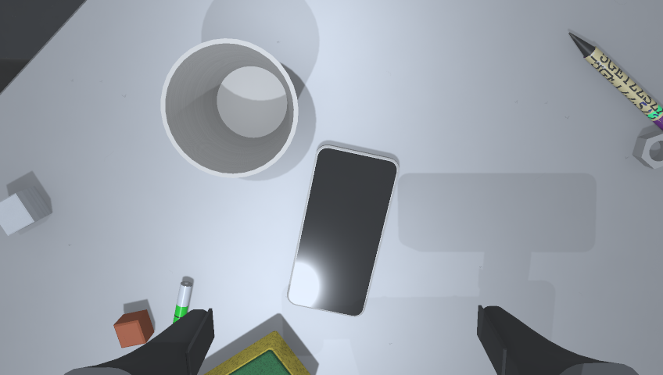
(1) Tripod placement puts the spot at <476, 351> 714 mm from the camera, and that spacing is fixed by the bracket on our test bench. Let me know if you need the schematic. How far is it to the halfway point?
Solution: 357 mm
